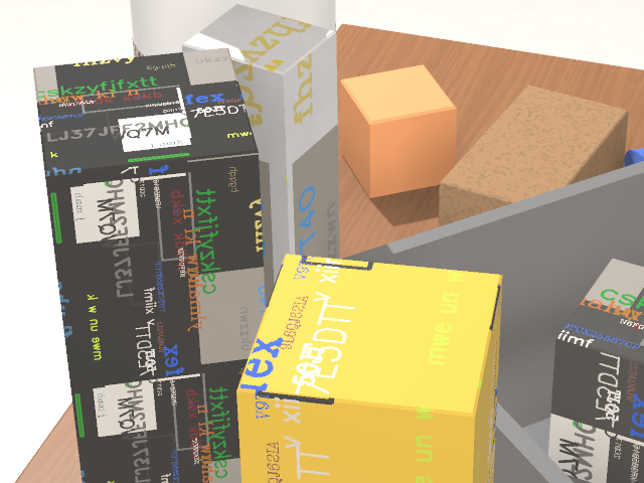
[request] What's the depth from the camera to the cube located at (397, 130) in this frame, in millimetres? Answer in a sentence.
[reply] Measured from the camera, the cube located at (397, 130) is 978mm away.
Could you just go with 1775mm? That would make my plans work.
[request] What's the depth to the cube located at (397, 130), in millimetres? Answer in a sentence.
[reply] The distance between the lens and the cube located at (397, 130) is 978mm.
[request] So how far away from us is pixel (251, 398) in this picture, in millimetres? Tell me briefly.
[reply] The distance from the camera to pixel (251, 398) is 557mm.
